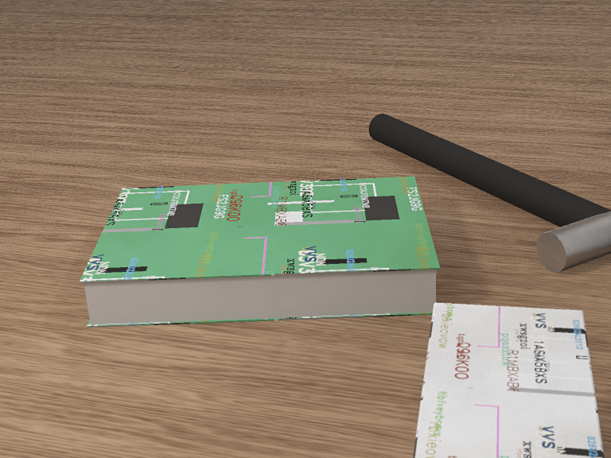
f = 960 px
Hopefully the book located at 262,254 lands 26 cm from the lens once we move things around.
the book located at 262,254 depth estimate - 58.7 cm
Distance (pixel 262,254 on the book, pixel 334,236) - 4.9 cm
